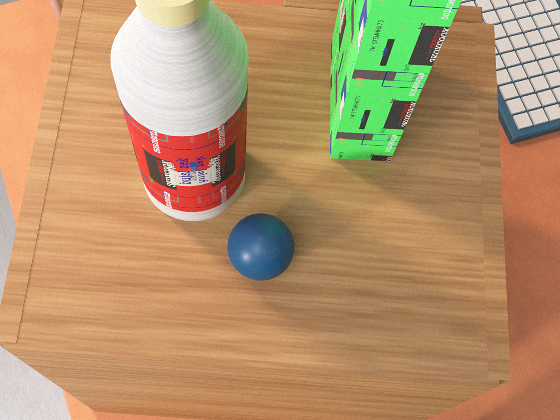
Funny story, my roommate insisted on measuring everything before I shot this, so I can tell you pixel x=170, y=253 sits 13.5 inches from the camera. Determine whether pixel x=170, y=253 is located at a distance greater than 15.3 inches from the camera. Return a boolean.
False
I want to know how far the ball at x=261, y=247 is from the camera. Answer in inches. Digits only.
12.4
